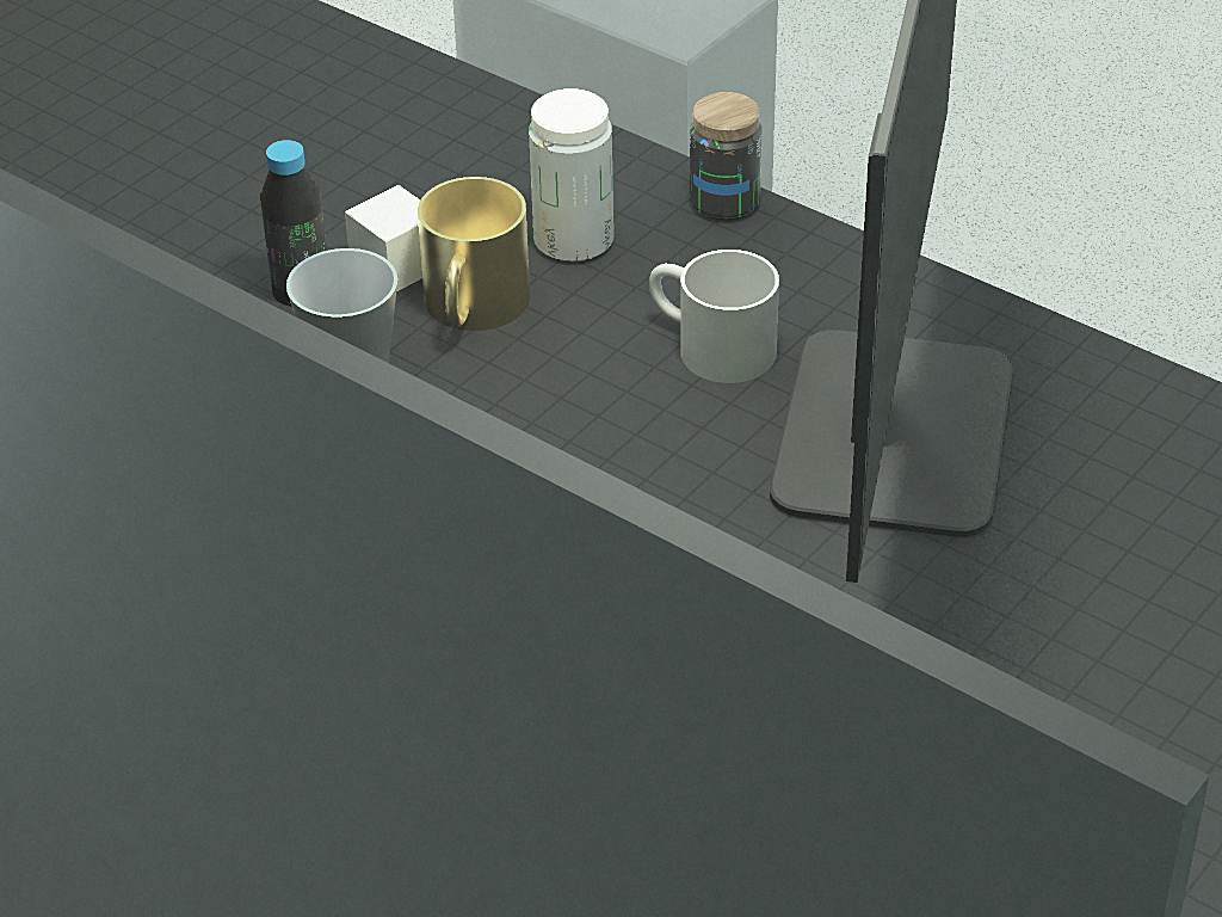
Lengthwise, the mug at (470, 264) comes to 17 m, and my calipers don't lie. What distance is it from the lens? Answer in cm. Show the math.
17 m can't be right, so I'll go by the picture.
Actual size ≈ 12.8 cm
Edge pixels: (470, 177), (477, 329)
Size in pixels = √((477 - 470)² + (329 - 177)²) = 152 px
Focal length ≈ 2590 px
Depth = focal length × actual size / size in pixels = 2590 × 12.8 / 152 = 218.1 cm
